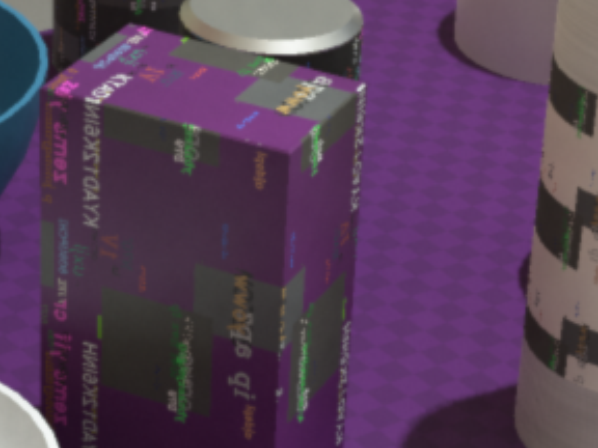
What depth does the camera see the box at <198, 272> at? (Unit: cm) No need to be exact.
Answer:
Approximately 86 centimetres.
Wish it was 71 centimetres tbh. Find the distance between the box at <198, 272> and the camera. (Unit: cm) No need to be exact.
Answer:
Approximately 86 centimetres.
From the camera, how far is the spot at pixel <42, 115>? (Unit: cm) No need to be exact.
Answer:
Approximately 86 centimetres.
